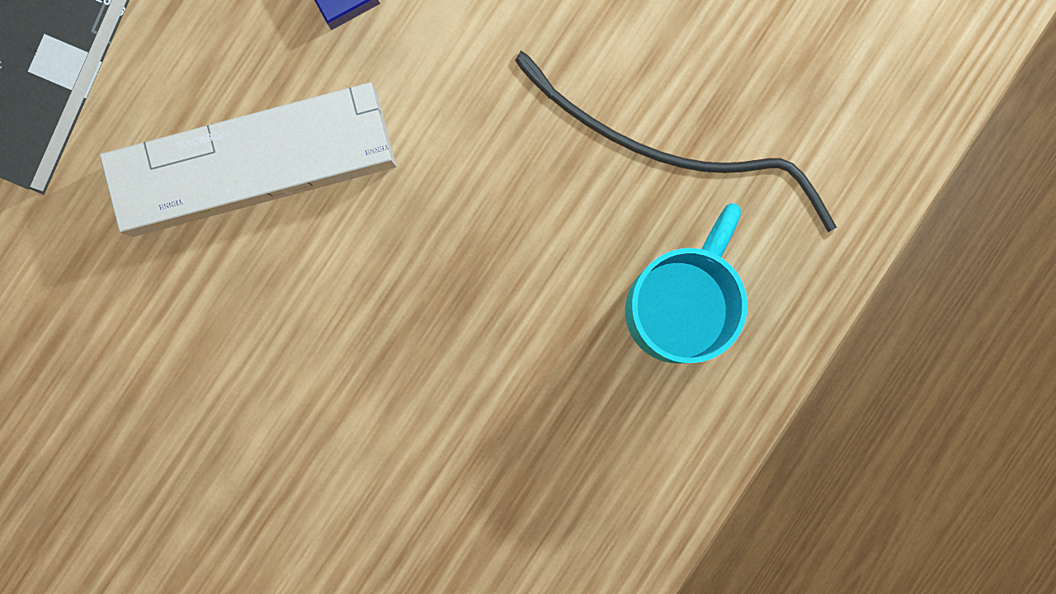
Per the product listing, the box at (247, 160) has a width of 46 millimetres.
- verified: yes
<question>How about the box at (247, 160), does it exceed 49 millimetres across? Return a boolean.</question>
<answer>false</answer>
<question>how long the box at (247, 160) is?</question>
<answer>approximately 150 millimetres</answer>
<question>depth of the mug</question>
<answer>approximately 895 millimetres</answer>
